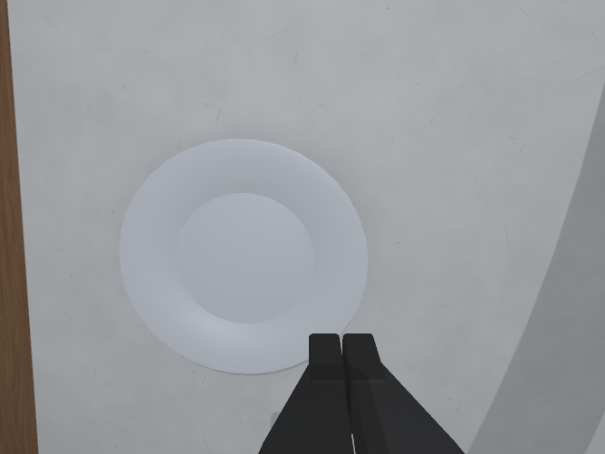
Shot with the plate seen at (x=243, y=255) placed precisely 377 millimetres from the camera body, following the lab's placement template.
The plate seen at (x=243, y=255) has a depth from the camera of 377 millimetres.
